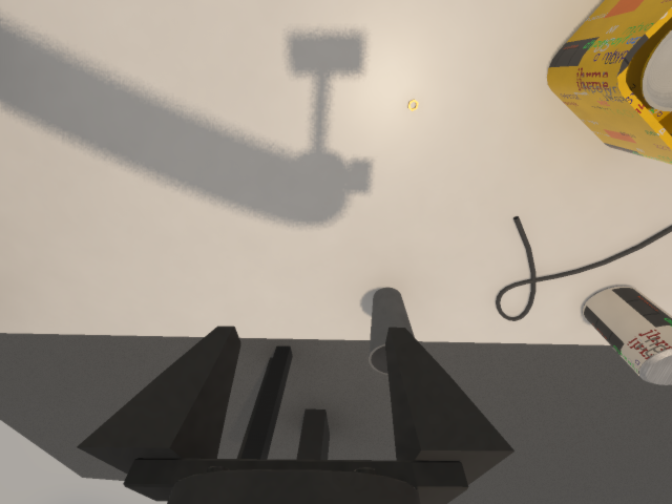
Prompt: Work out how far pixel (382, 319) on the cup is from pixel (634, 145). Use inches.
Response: 12.2

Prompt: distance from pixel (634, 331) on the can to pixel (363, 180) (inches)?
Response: 15.3

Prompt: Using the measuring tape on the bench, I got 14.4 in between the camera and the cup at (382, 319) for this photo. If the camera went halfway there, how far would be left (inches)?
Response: 7.2

